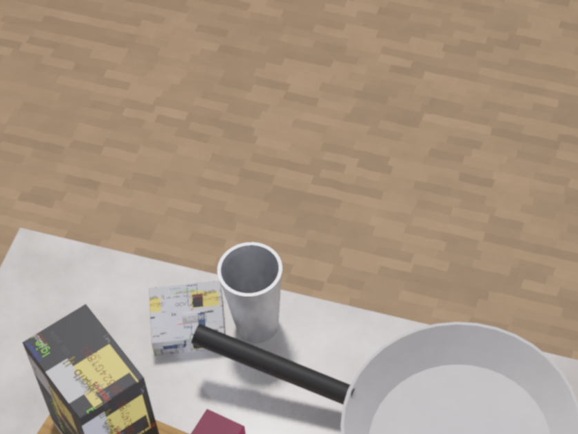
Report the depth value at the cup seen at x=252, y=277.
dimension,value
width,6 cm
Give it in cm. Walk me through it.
Physical span: about 6.0 cm, as given
Edge pixels: (223, 292), (280, 292)
Apparent span = 280 - 223 = 57 px
Focal length: about 1530 px
Depth = focal length * physical span / apparent span = 1530 * 6.0 / 57 = 161.1 cm
